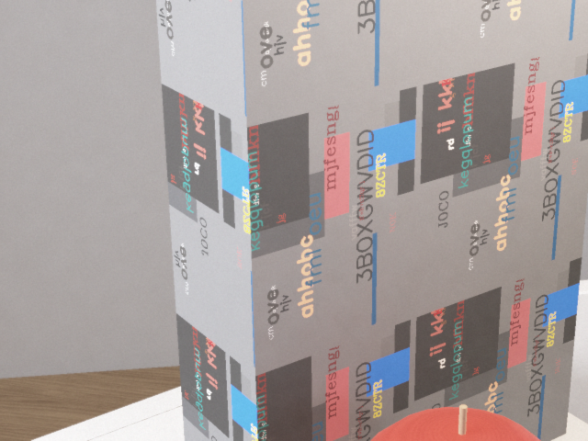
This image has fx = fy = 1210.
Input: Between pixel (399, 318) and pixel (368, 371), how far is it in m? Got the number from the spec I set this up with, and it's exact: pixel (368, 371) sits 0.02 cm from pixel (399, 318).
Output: I think there's been a mix-up: it looks like 0.02 meters, not 0.02 cm.
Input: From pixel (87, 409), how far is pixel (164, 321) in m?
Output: roughly 0.31 meters
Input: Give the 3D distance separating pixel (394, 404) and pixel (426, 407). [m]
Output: roughly 0.02 meters
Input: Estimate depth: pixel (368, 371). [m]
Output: roughly 0.45 meters
